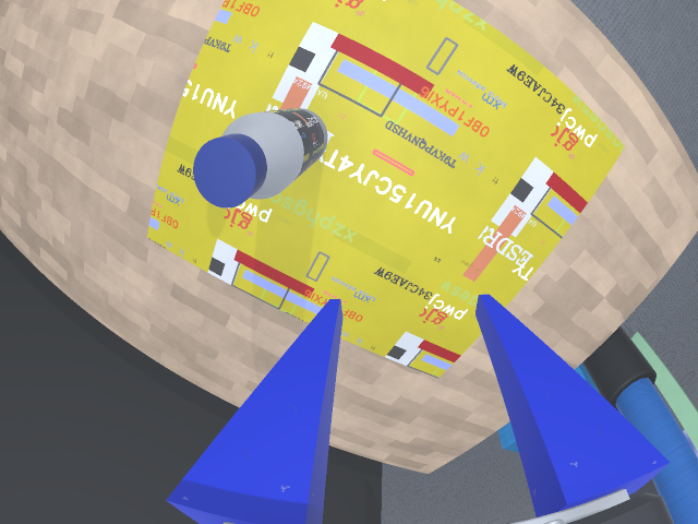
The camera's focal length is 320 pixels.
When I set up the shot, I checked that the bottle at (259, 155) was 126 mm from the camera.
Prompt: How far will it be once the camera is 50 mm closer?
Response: That comes to 76 mm.

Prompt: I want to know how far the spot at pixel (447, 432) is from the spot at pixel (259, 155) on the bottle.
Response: I get 415 mm.

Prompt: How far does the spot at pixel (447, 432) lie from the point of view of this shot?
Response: Depth: 385 mm.

